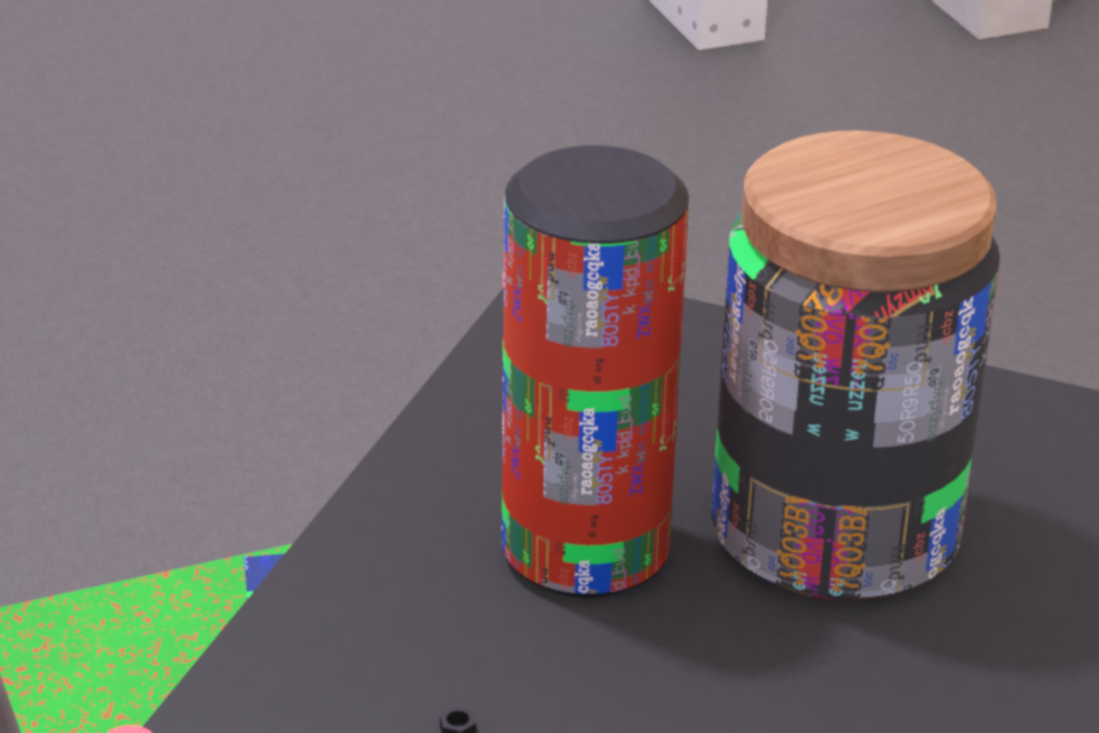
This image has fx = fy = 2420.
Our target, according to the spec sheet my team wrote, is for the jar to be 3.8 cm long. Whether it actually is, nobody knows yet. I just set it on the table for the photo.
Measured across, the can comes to 5.2 cm.
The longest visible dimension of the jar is 14.3 cm.
